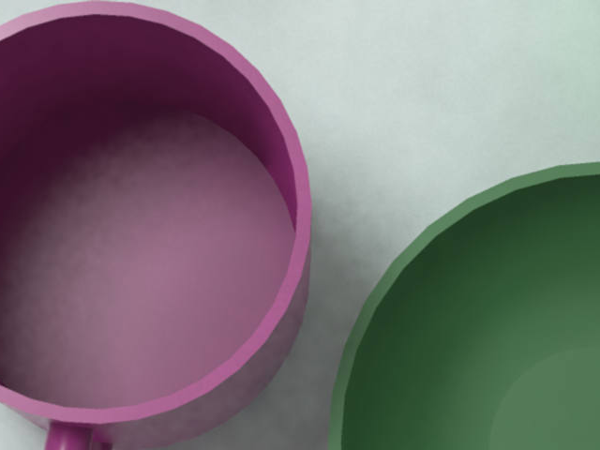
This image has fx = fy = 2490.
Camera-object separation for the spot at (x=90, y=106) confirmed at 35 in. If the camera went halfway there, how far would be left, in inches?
17.5
